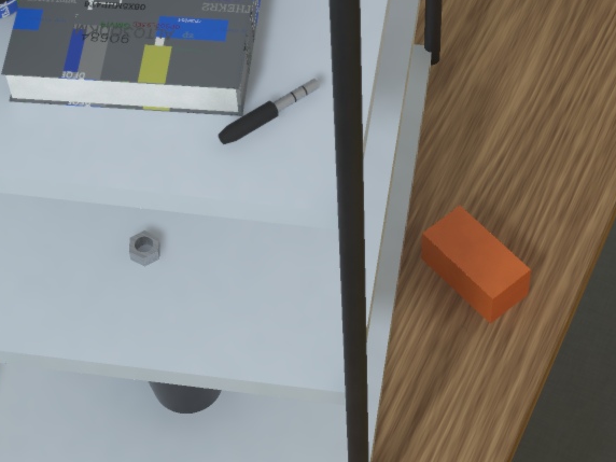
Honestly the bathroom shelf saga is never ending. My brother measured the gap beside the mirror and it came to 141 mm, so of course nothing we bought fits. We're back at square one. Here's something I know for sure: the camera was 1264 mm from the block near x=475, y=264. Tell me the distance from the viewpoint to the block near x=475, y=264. 1264 mm
